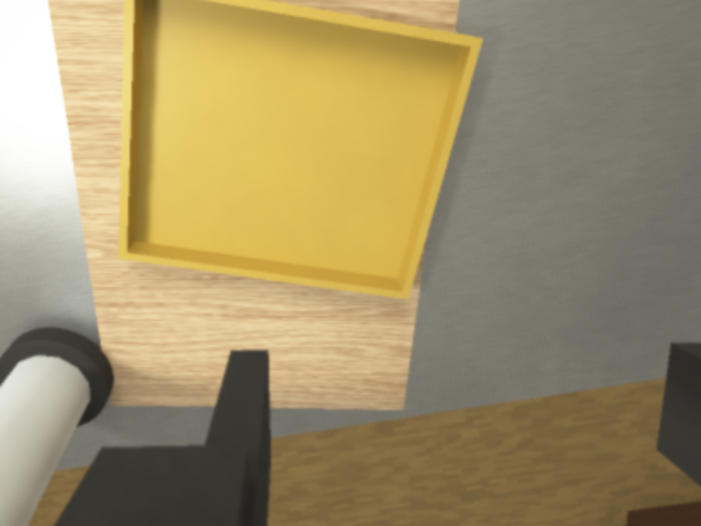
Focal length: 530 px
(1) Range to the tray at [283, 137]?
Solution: approx. 0.356 m
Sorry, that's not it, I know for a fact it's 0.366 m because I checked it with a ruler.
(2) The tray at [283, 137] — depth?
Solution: 0.366 m
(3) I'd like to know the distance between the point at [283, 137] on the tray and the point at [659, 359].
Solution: approx. 0.371 m
